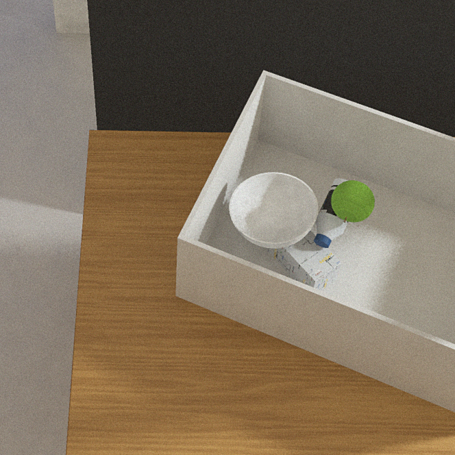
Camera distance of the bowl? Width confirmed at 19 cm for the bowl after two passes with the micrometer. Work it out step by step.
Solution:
Actual size = 19.0 cm (from the question)
Opposite edges: (244, 180), (302, 238)
Size in the image = √((302 − 244)² + (238 − 180)²) = 82 px
Focal length ≈ 1080 px
Distance from the camera = focal length × actual size / size in the image = 1080 × 19.0 / 82 = 250.2 cm
